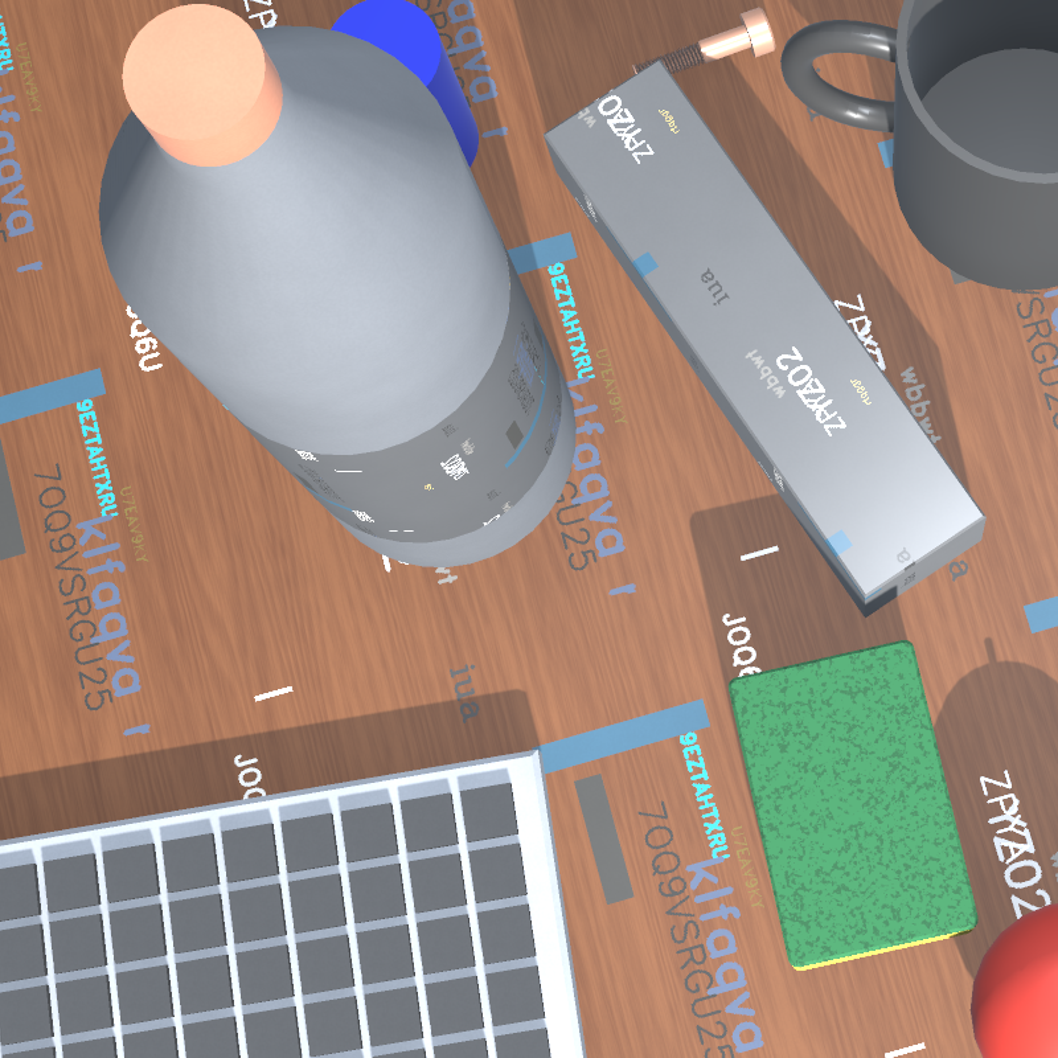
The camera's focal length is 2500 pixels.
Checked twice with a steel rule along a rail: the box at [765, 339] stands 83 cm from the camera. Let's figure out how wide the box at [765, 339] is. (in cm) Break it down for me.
Depth ≈ 83.0 cm (your figure)
Edges: (701, 379), (826, 292)
Apparent size = √((826 − 701)² + (379 − 292)²) = 152 px
Physical size = depth × apparent size ÷ focal length = 83.0 × 152 ÷ 2500 = 5.0 cm
